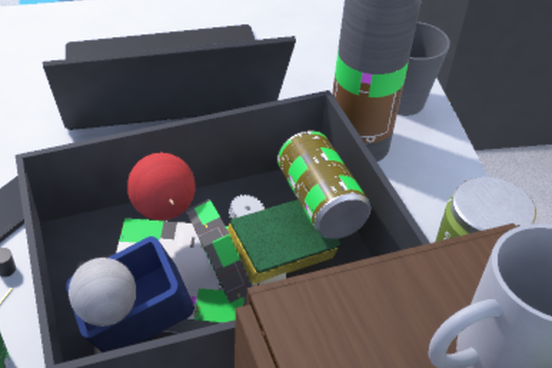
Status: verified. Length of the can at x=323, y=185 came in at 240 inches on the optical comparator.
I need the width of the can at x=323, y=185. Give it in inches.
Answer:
2.5 inches
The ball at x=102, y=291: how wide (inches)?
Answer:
2.5 inches
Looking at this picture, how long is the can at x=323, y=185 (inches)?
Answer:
Roughly 5.2 inches. The 240 inches figure must have the wrong number or unit.
